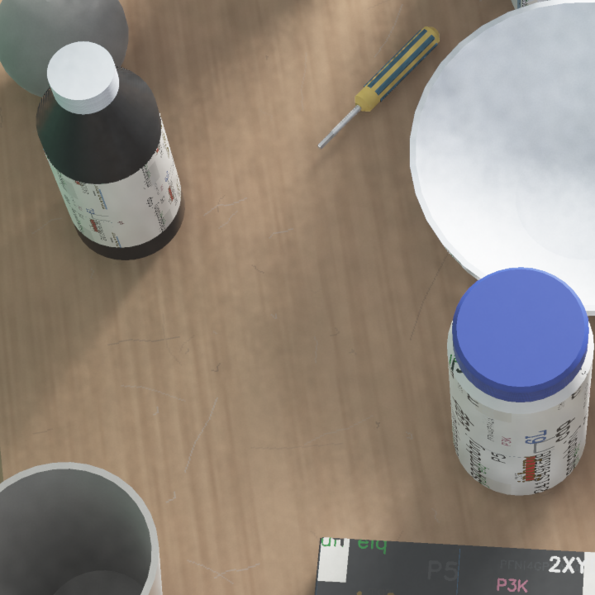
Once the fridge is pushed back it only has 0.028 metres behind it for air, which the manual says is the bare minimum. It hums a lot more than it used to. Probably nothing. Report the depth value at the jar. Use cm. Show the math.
Physical size ≈ 6.1 cm
Edge pixels: (449, 375), (589, 387)
Size in pixels = √((589 − 449)² + (387 − 375)²) = 141 px
Focal length ≈ 2250 px
Distance = focal length × physical size ÷ size in pixels = 2250 × 6.1 ÷ 141 = 97.3 cm
